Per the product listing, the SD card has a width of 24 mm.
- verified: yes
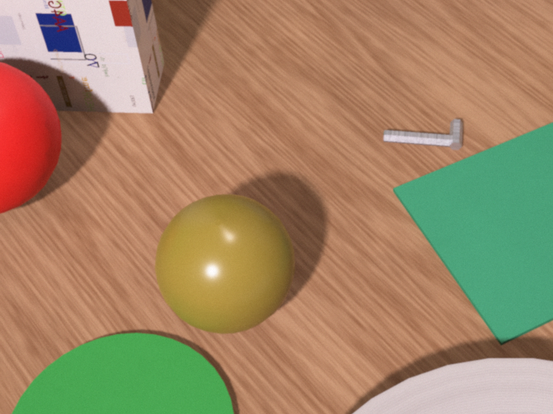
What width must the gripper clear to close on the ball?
55 mm.

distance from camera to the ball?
361 mm.

